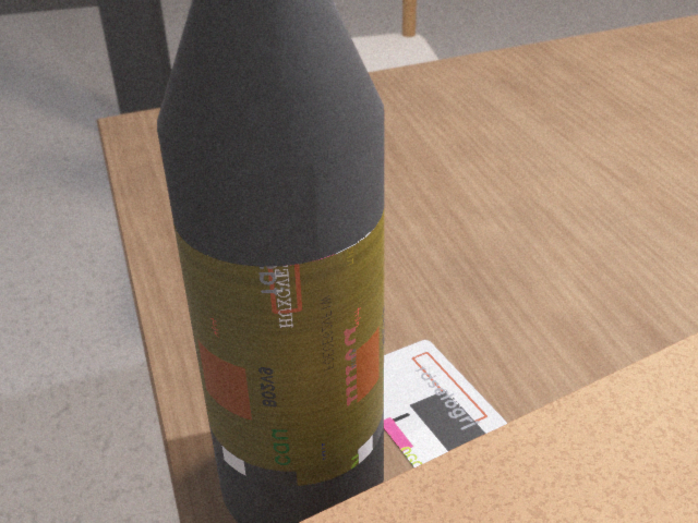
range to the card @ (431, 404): 42.2 cm.
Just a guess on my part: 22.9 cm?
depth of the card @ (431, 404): 42.2 cm.
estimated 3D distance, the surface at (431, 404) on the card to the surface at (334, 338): 14.3 cm.
